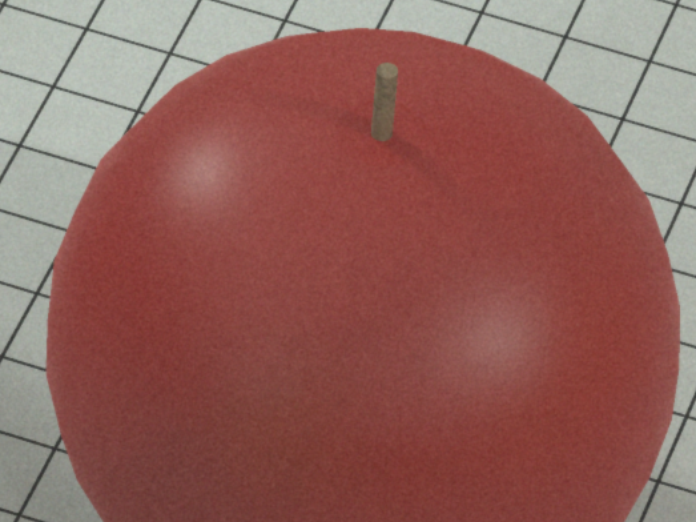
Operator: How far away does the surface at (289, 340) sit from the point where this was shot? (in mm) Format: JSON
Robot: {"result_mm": 673}
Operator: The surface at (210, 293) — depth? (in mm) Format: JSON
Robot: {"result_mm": 677}
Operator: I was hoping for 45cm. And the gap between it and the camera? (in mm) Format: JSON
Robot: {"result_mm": 677}
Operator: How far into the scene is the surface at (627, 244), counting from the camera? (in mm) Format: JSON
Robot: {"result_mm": 691}
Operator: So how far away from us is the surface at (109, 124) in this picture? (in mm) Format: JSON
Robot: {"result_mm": 782}
